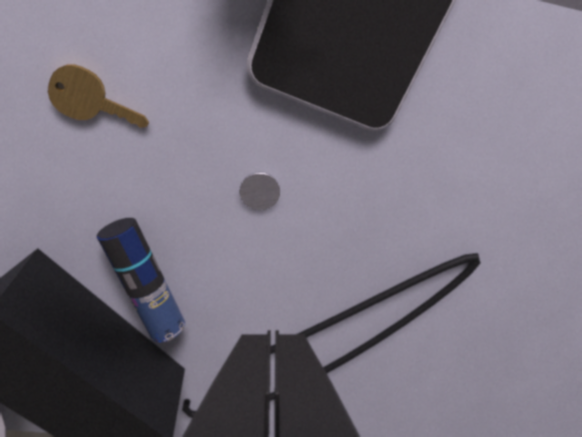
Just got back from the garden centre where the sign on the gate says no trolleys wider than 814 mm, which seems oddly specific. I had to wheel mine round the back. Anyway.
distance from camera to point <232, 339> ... 294 mm
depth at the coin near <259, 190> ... 246 mm
